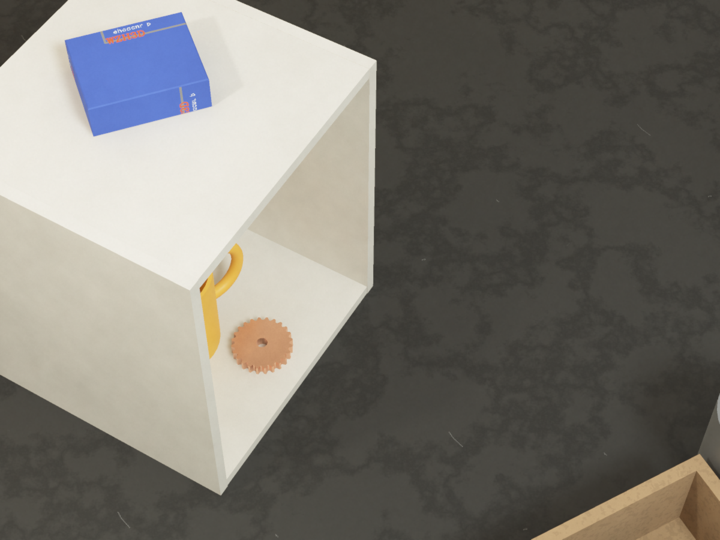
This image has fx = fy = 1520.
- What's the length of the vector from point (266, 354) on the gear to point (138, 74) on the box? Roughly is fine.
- 29 centimetres
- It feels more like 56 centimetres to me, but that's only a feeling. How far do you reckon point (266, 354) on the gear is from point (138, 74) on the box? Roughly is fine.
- 29 centimetres
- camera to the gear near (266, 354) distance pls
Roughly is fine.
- 121 centimetres
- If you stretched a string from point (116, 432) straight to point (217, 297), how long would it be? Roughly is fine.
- 14 centimetres
